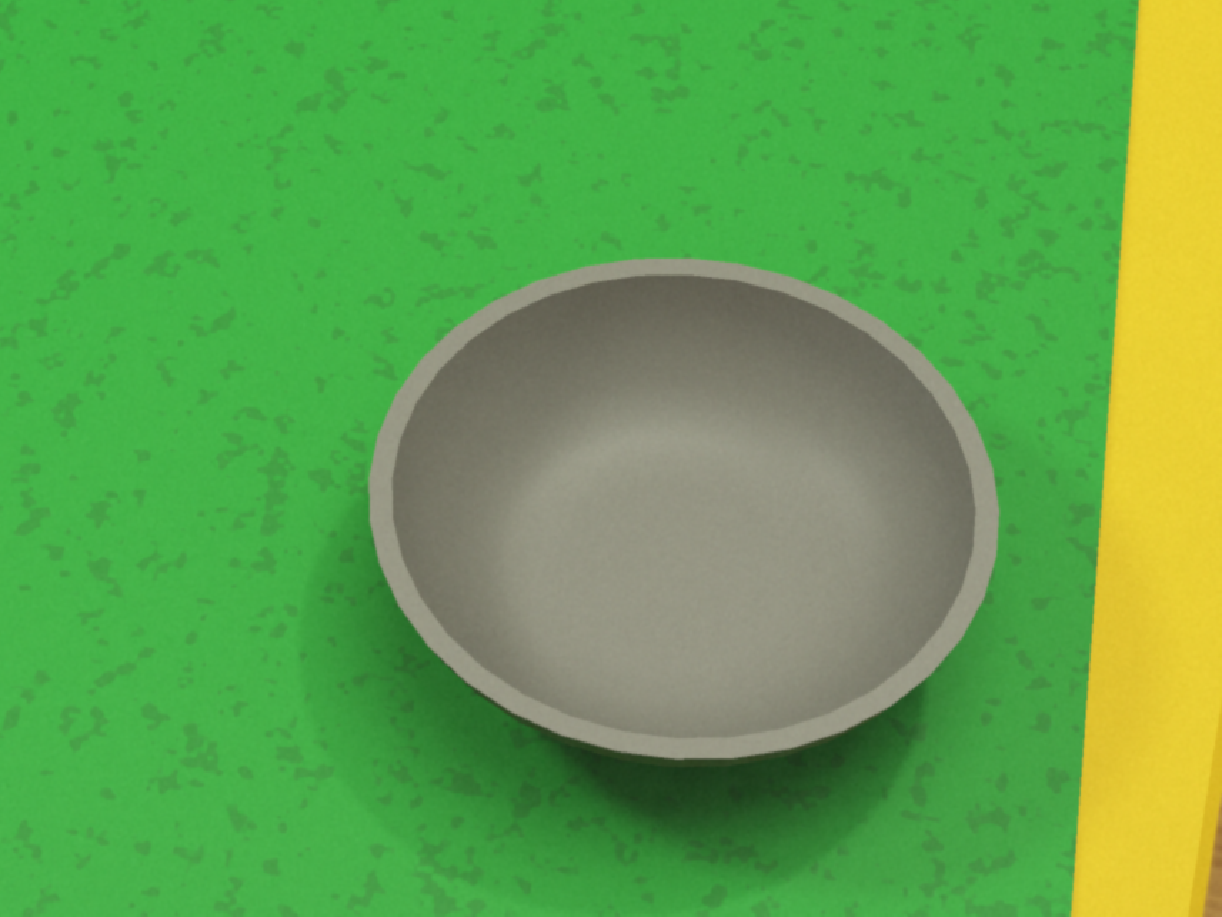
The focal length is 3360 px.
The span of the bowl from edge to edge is 81 millimeters.
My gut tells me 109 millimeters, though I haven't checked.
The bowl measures 81 millimeters across.
